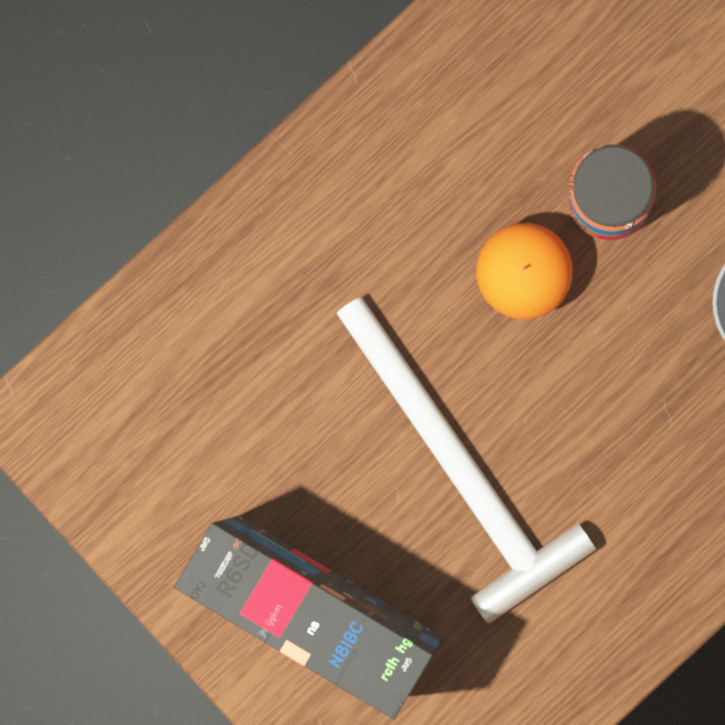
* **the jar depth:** 2.04 meters
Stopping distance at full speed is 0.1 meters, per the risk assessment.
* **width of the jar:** 0.07 meters
